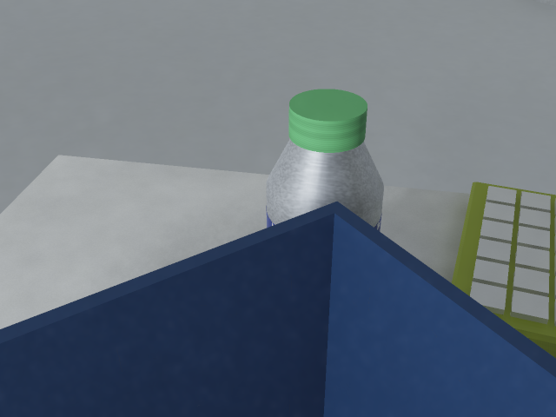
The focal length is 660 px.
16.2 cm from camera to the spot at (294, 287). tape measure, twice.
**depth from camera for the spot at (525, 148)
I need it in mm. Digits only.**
1666

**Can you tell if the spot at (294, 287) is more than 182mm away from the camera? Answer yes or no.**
no

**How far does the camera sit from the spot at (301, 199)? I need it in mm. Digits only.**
218

